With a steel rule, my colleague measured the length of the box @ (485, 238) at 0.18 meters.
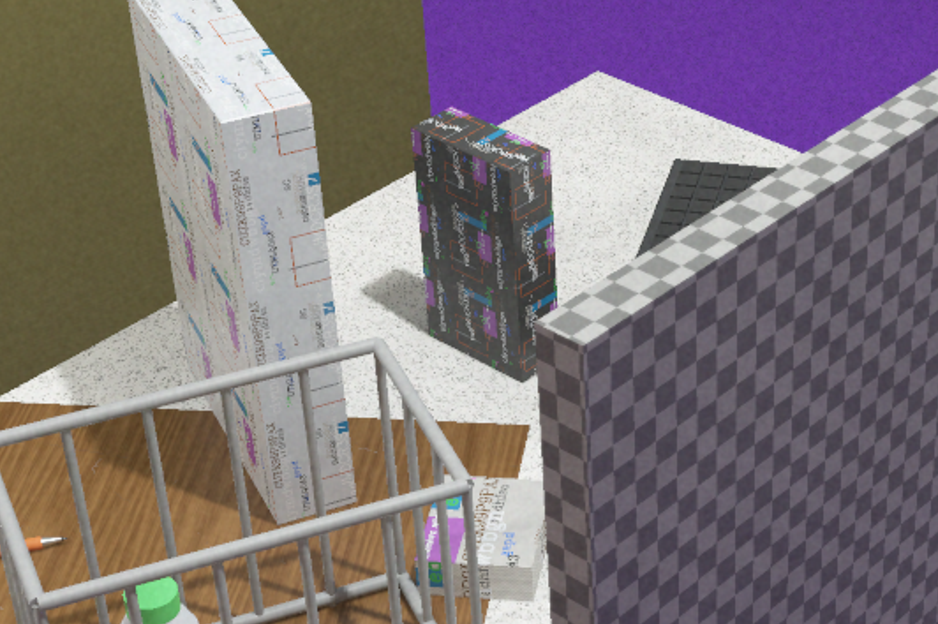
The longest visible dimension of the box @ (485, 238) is 0.18 meters.
